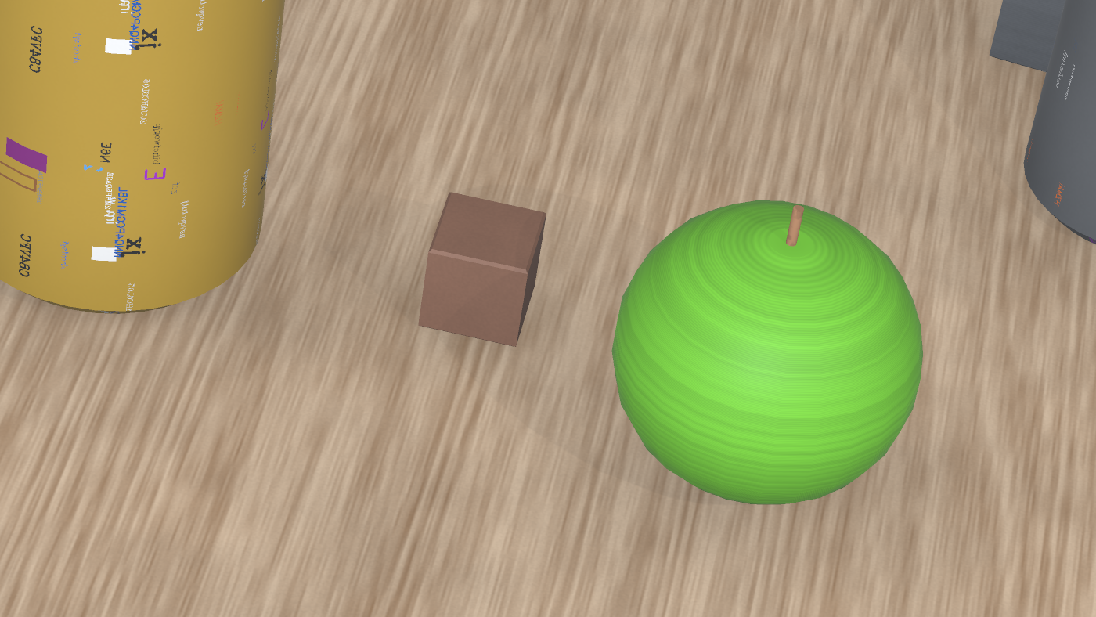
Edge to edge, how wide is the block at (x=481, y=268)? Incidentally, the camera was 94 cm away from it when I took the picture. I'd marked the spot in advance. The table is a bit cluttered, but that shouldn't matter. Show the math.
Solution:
Distance = 94.0 cm, as given
Edges: (428, 257), (535, 280)
Size in the image = sqrt((535 - 428)^2 + (280 - 257)^2) = 109 px
Focal length: about 3850 px
Actual size = distance * size in the image / focal length = 94.0 * 109 / 3850 = 2.7 cm
